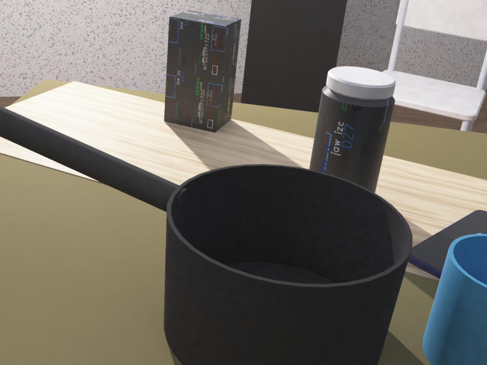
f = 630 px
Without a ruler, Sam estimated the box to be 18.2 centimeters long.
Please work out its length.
14.8 centimeters
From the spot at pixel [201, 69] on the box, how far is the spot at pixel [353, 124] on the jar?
25.8 centimeters
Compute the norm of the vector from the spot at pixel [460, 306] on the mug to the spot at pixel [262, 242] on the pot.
17.7 centimeters
